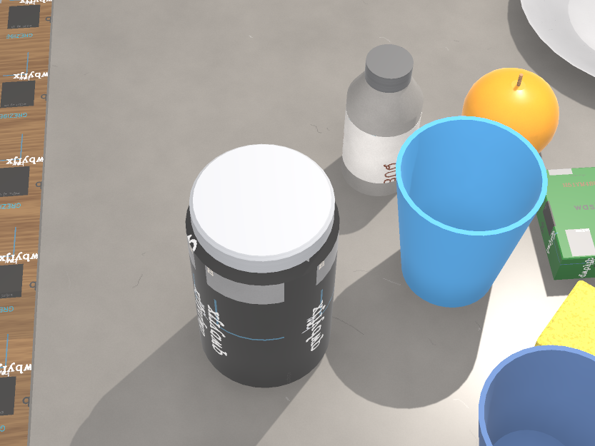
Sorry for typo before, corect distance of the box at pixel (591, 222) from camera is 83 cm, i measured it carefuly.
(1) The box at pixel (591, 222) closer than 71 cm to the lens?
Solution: no
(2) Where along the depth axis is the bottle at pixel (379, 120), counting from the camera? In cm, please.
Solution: roughly 80 cm
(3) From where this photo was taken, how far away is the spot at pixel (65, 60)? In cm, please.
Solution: roughly 97 cm
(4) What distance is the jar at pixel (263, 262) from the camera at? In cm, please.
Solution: roughly 63 cm
